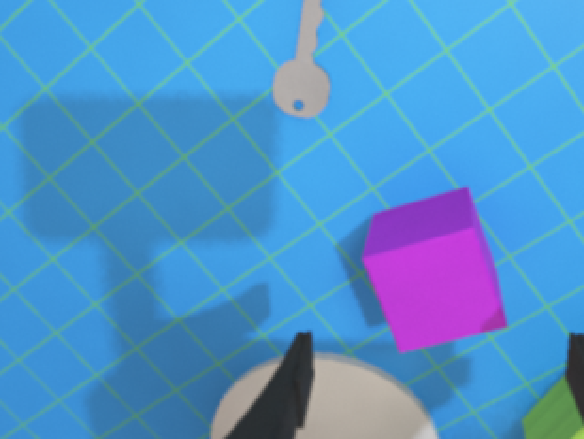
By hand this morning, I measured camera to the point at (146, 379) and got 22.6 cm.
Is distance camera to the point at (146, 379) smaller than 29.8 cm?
Yep.
